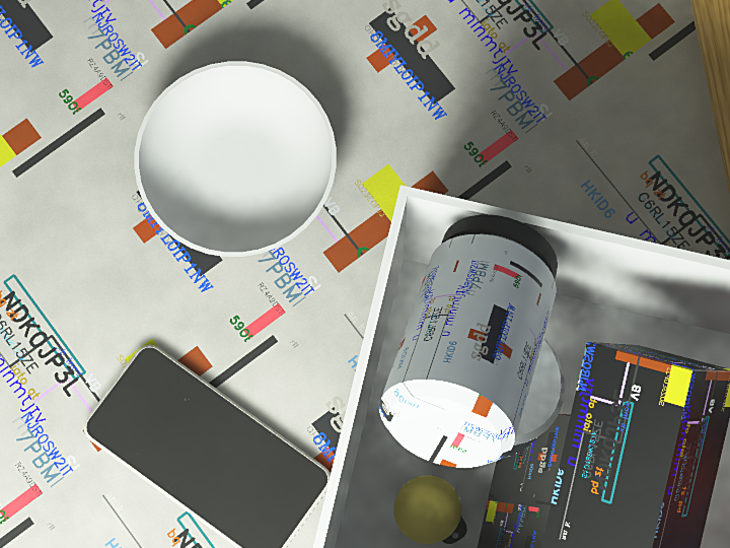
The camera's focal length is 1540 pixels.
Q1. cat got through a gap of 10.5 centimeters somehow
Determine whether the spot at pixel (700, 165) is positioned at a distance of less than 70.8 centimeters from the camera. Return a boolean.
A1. false

